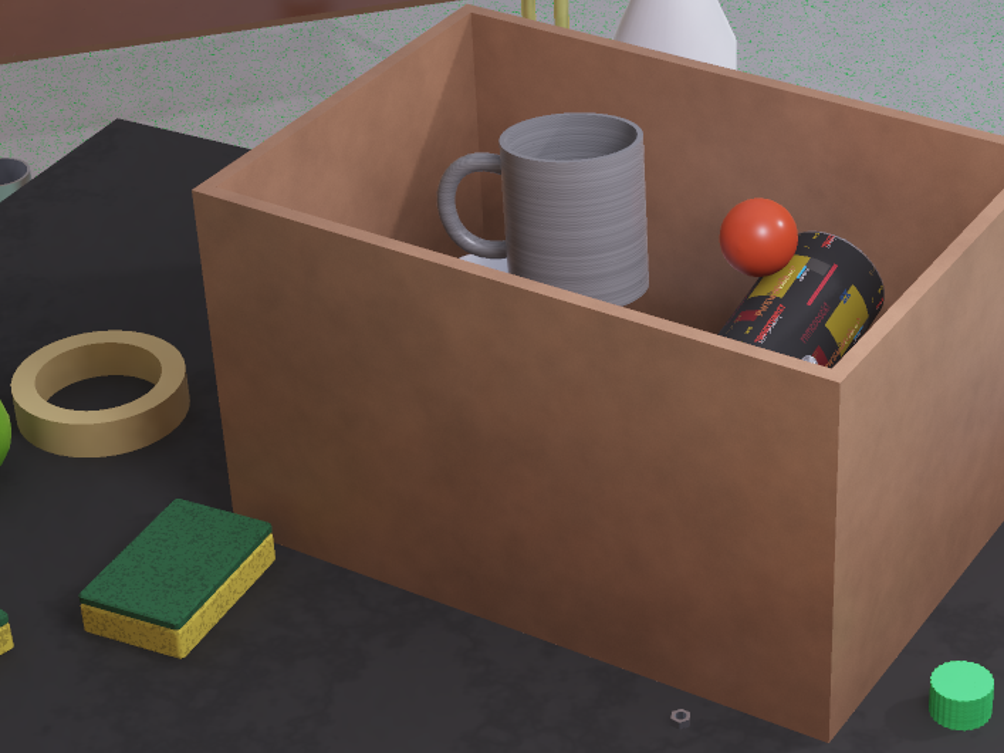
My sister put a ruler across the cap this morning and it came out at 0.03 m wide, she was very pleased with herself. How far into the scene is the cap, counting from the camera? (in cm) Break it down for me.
Physical span ≈ 3.0 cm (given)
Endpoints: (929, 695), (991, 695)
Span in the image = 991 - 929 = 62 px
Focal length ≈ 2610 px
Depth = focal length × physical span / span in the image = 2610 × 3.0 / 62 = 126.3 cm
